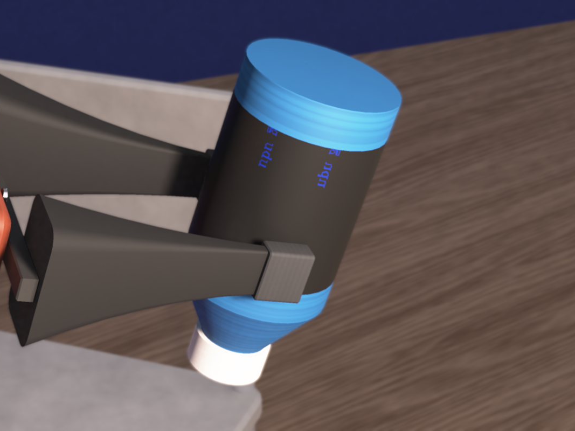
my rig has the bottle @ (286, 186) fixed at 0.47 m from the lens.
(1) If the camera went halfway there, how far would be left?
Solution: 0.235 m
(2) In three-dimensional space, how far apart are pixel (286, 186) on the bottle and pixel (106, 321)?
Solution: 2.285 m
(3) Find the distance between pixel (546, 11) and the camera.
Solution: 4.284 m
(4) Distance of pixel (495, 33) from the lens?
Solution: 4.235 m
